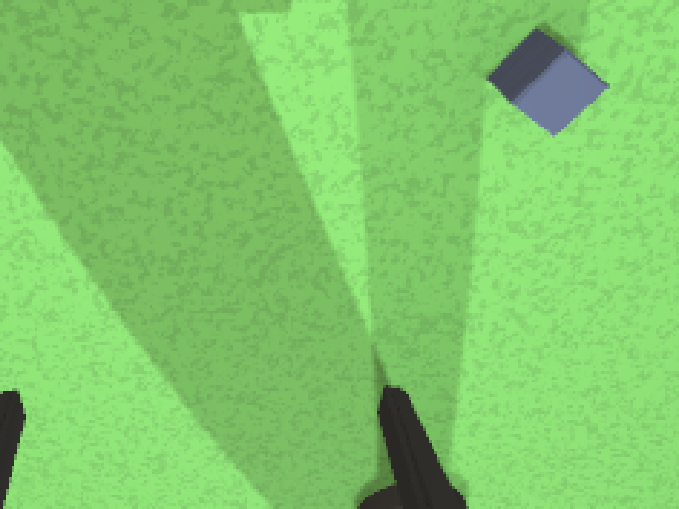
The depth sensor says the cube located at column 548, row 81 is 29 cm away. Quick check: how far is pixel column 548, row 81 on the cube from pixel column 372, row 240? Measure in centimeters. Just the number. 12.4
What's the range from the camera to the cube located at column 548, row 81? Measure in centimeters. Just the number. 29
